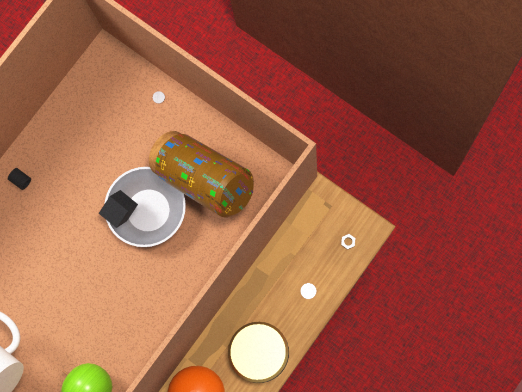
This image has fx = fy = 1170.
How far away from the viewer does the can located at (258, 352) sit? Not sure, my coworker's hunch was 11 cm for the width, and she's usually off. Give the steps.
Real size ≈ 8.4 cm
Edges: (237, 374), (279, 331)
Size in the image = √((279 - 237)² + (374 - 331)²) = 60 px
Depth = focal length · real size / size in the image = 1170 · 8.4 / 60 = 163.8 cm
